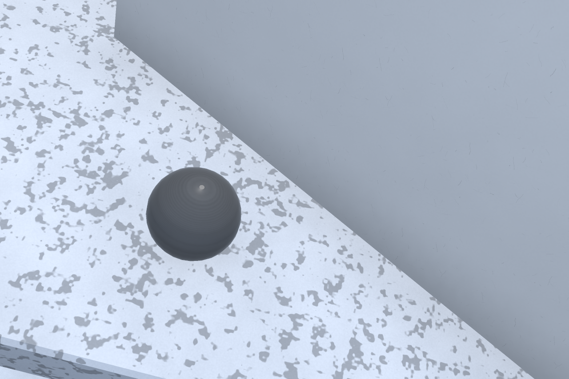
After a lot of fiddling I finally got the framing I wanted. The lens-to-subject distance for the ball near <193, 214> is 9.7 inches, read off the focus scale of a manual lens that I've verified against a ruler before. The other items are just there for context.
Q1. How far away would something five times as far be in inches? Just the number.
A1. 48.5

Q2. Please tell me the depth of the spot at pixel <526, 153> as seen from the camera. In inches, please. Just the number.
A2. 8.9

